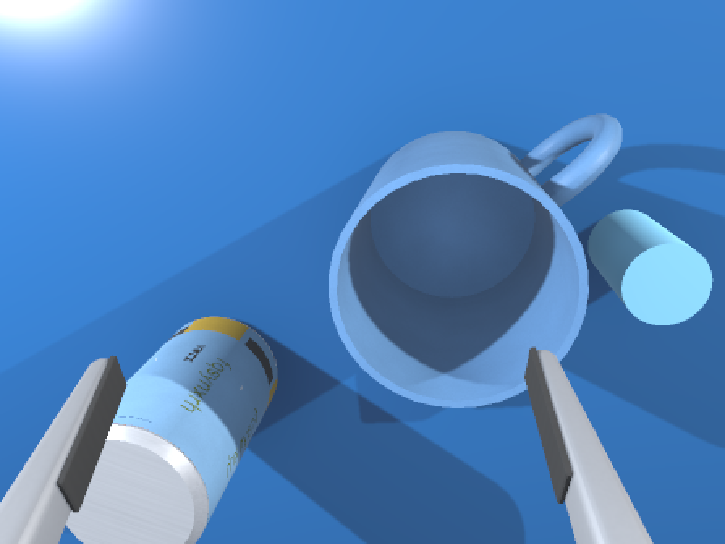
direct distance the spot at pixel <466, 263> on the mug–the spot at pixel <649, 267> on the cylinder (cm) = 9.5
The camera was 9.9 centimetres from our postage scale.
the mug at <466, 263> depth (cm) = 32.9
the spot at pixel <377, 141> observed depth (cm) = 32
